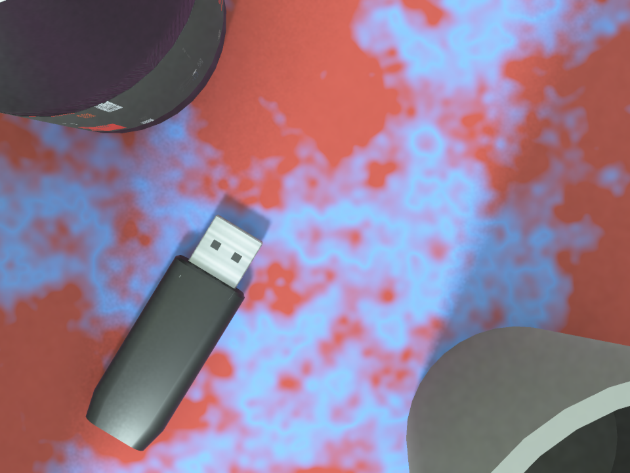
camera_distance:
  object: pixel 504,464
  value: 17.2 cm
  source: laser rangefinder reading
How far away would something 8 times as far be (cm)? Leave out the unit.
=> 137.6
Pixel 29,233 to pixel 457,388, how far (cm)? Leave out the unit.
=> 12.8
